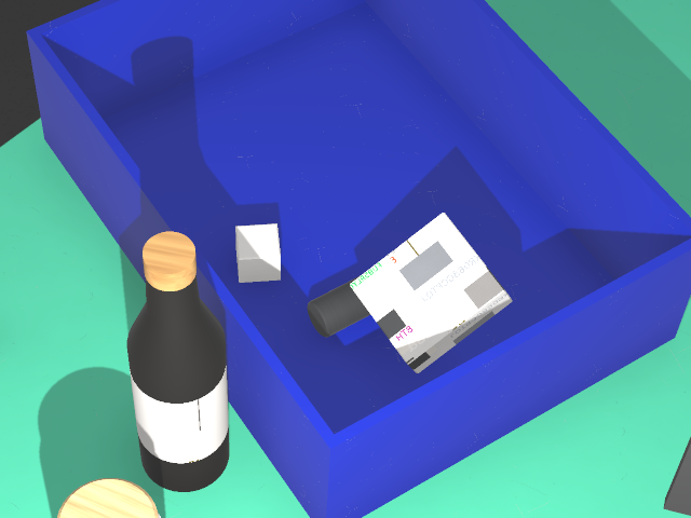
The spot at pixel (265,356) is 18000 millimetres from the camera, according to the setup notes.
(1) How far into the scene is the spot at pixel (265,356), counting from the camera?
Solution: 18000 millimetres can't be right. It looks like about 1033 millimetres.
